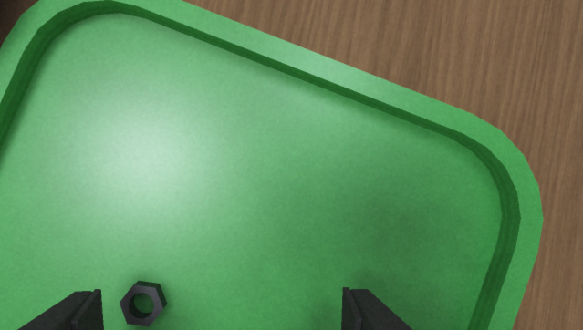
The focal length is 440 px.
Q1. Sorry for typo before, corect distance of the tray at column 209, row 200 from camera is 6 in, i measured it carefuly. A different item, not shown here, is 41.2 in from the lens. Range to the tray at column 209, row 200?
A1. 6 in

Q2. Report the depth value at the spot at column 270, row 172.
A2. Approx. 6.1 in

